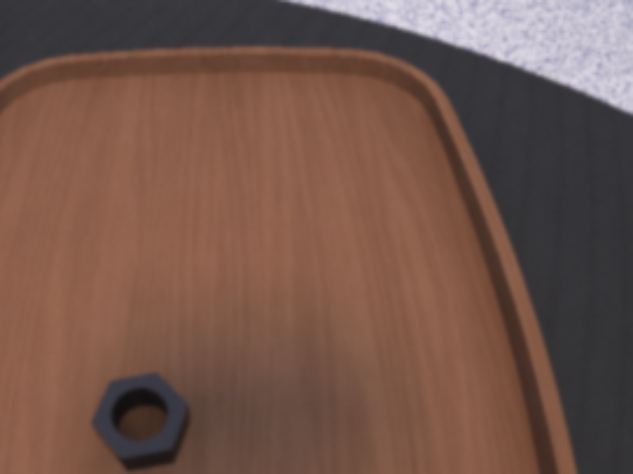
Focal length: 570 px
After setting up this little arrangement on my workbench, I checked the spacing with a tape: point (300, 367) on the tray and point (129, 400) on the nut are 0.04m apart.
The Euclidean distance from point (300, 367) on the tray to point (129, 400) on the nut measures 0.04m.
